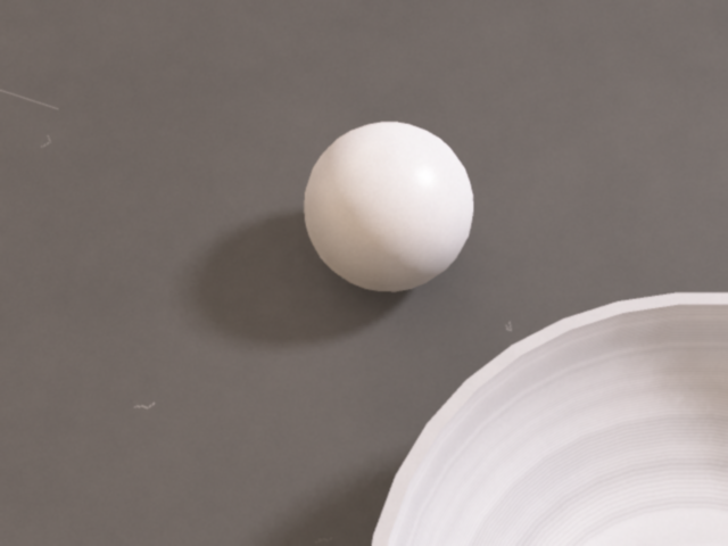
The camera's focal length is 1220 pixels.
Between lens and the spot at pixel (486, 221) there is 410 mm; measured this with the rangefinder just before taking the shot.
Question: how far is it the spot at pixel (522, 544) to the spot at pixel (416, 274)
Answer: I get 86 mm.

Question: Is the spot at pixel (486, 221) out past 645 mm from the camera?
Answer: Nope

